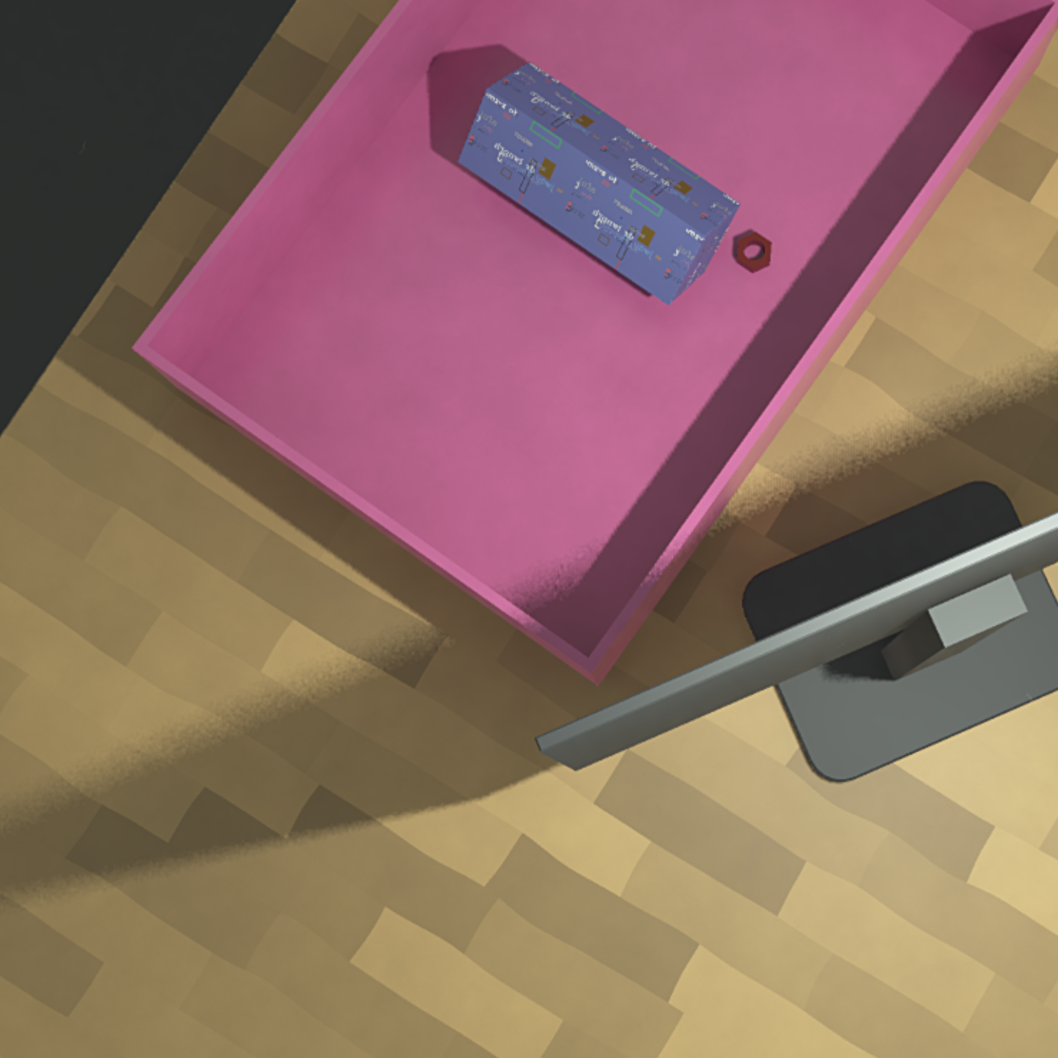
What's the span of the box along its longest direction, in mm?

206

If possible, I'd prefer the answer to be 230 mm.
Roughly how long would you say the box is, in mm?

206

